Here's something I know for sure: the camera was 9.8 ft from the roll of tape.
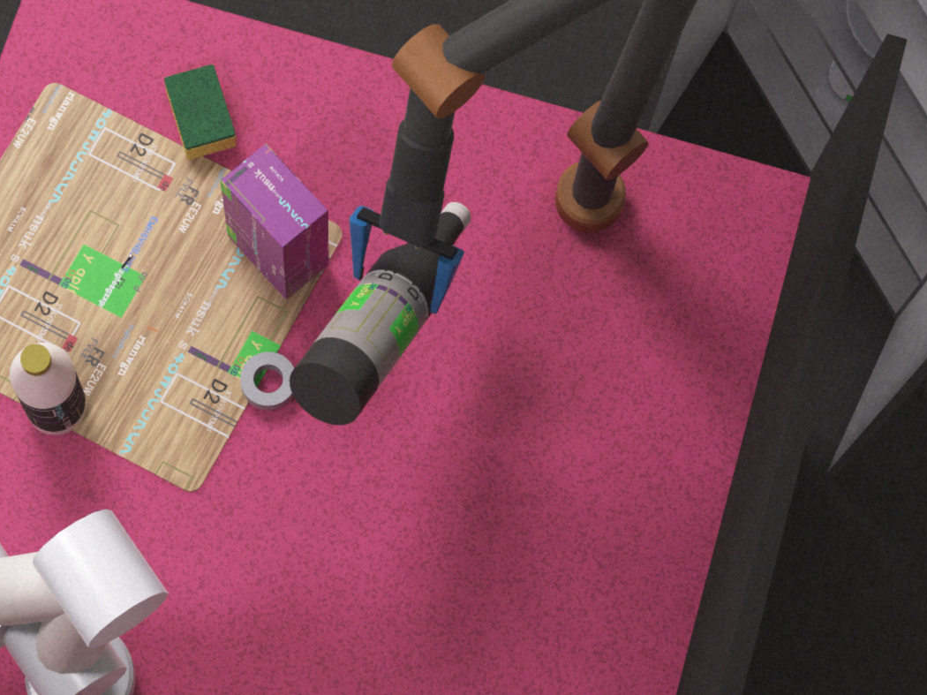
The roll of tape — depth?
9.8 ft.
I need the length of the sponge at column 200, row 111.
0.4 ft.
